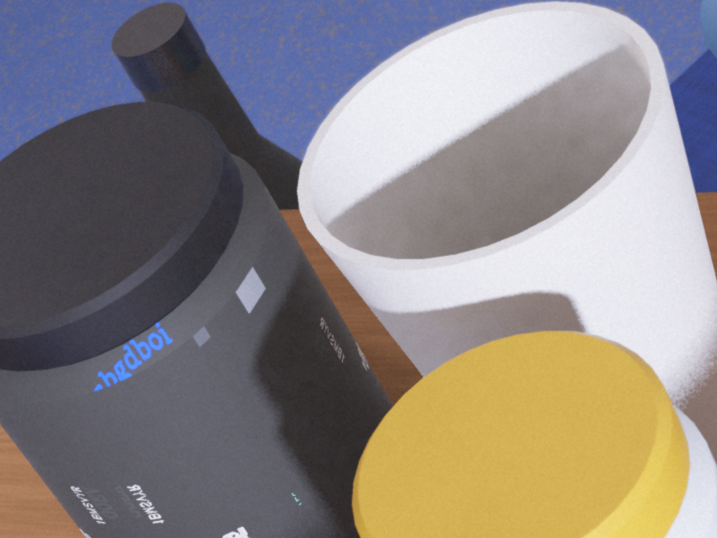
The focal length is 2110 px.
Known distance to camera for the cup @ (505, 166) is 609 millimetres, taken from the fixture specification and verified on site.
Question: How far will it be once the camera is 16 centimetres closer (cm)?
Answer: 44.9

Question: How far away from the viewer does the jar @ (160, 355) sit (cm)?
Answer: 57.5

